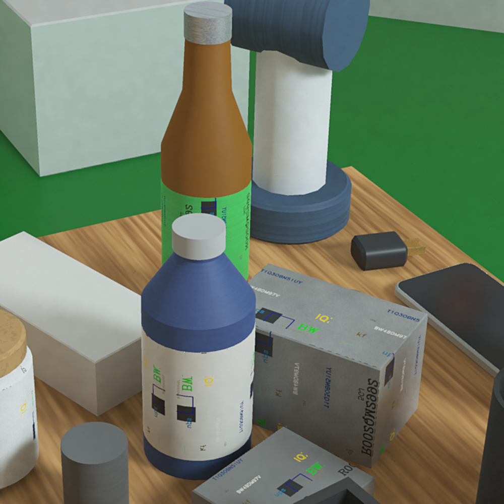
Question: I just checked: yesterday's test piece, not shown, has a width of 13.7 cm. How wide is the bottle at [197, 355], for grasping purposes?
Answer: 6.5 cm

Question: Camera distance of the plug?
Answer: 97.8 cm

